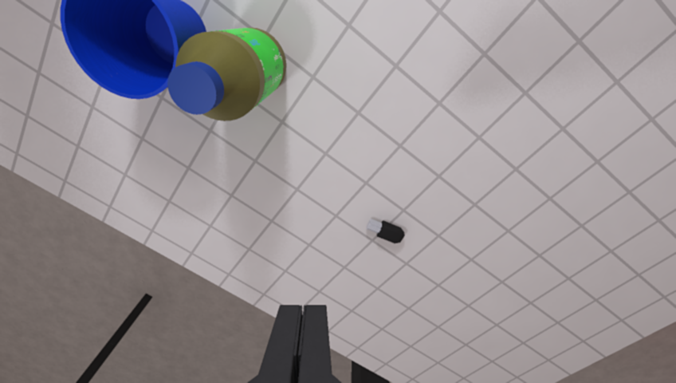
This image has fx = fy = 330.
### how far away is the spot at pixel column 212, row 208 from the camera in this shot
It's 0.4 m away.

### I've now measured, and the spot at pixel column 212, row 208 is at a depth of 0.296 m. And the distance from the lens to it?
That's given as 0.296 m.

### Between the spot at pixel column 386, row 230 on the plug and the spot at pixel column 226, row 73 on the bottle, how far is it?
0.181 m

